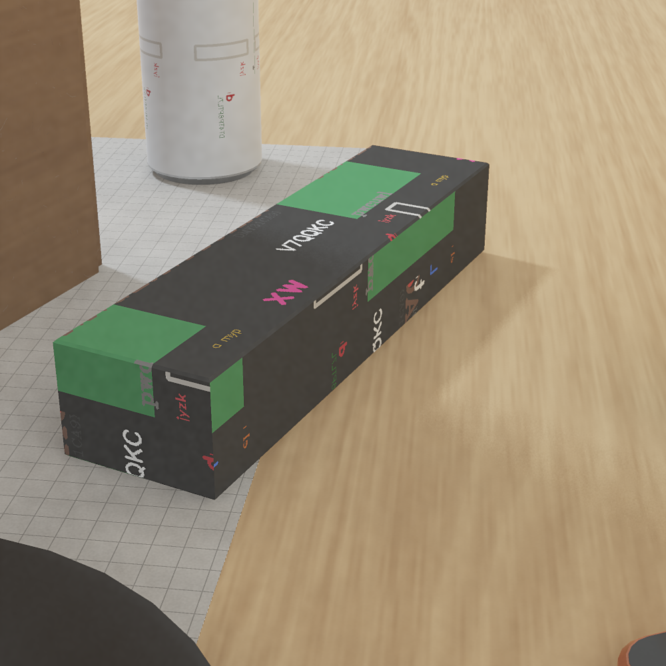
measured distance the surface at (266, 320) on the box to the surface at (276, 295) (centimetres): 1.7
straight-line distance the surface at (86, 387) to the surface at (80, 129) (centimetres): 14
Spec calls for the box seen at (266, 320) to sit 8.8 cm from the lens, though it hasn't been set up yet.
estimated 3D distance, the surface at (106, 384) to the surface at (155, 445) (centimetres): 2.1
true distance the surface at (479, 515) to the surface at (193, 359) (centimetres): 8.5
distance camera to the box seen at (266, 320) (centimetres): 34.5
